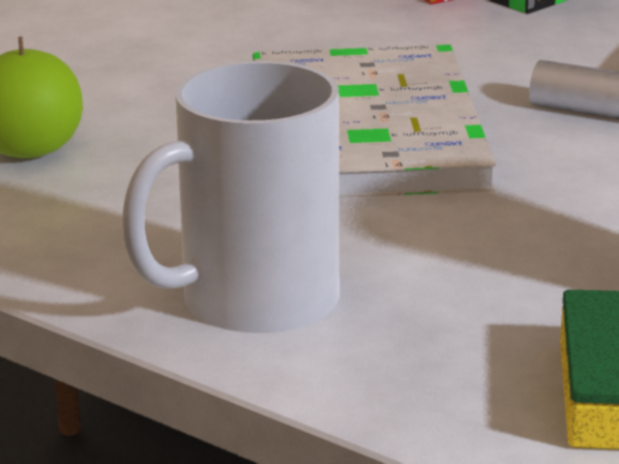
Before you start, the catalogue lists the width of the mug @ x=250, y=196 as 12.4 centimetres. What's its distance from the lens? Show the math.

Real span = 12.4 cm (your figure)
Edges: (125, 196), (338, 196)
Span in pixels = 338 − 125 = 213 px
Focal length ≈ 1910 px
Distance from the camera = focal length × real span ÷ span in pixels = 1910 × 12.4 ÷ 213 = 111.2 cm
